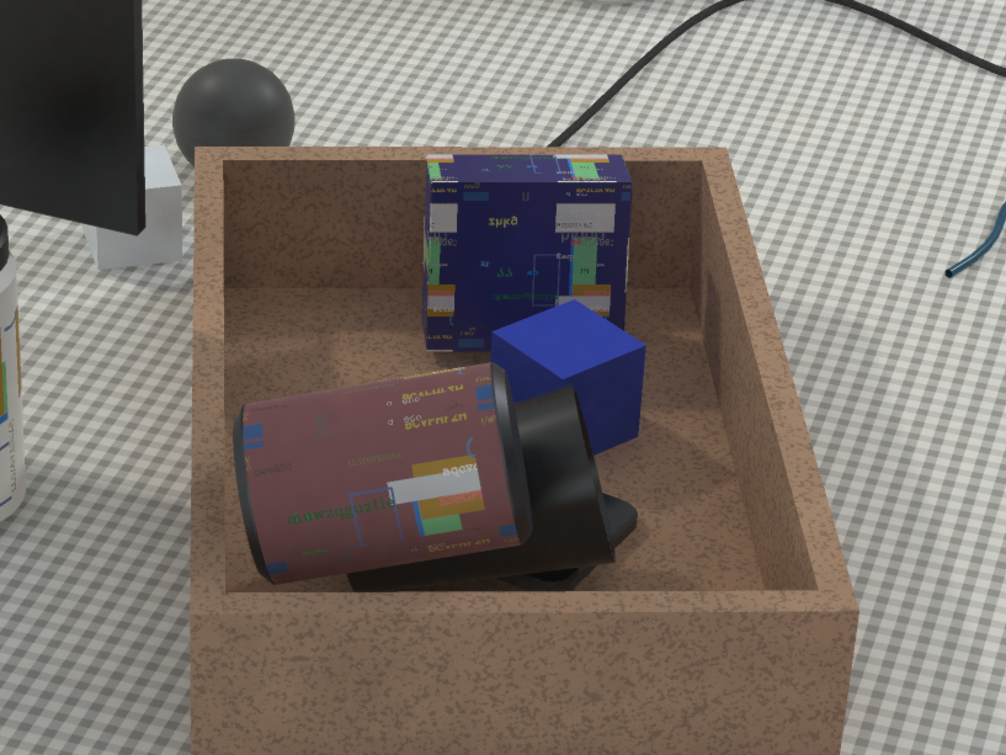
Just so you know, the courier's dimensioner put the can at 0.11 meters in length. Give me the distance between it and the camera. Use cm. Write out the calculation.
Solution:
Real size = 11.0 cm (as stated)
Edges: (239, 498), (521, 451)
Size in the image = √((521 - 239)² + (498 - 451)²) = 286 px
Focal length ≈ 3130 px
Distance from the camera = focal length · real size / size in the image = 3130 · 11.0 / 286 = 120.4 cm
